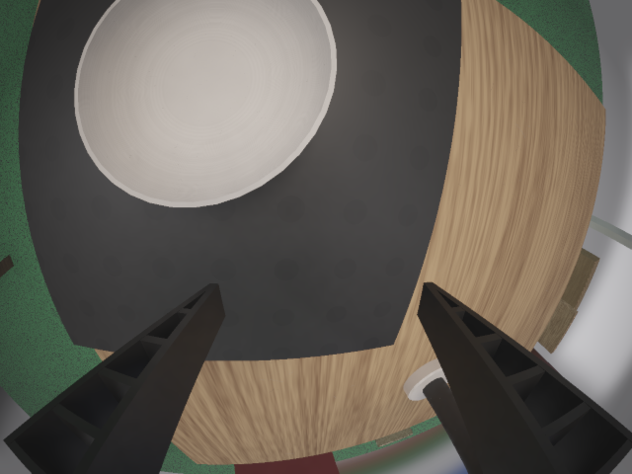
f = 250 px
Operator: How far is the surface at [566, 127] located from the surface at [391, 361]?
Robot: 45.5 cm
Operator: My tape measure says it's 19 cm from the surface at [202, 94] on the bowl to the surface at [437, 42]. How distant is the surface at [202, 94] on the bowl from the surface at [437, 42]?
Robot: 19 cm
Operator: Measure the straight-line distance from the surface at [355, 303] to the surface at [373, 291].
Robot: 2 cm
